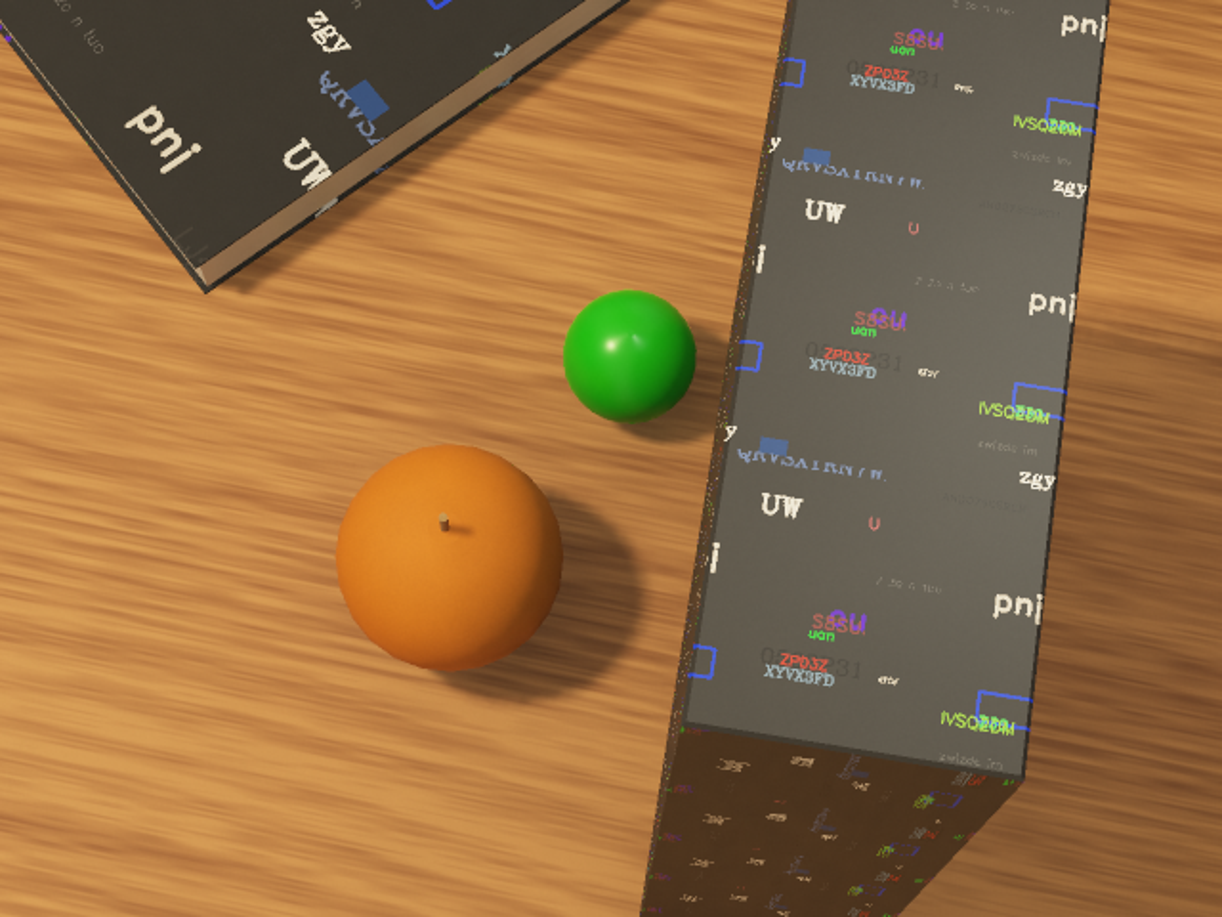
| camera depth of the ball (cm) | 71.6 |
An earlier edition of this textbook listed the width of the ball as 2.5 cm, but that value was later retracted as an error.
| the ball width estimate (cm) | 3.9 |
